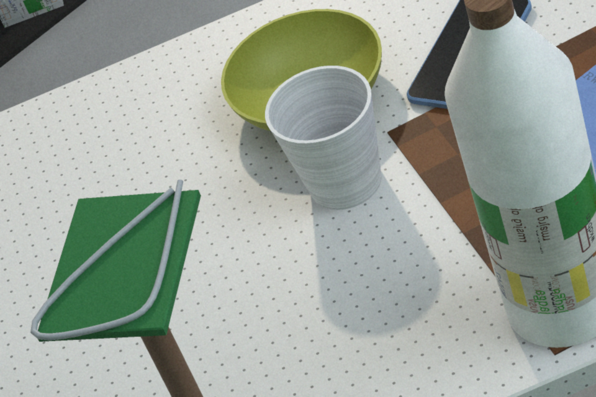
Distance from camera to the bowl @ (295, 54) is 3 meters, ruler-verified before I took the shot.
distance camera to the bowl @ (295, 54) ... 3 meters
